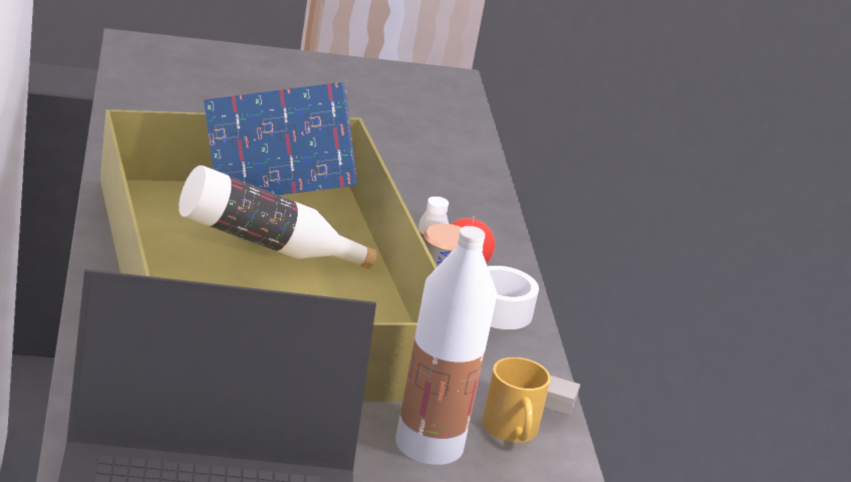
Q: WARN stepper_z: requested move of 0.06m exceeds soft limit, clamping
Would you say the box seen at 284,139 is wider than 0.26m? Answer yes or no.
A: no
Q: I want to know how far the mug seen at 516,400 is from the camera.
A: 2.24m
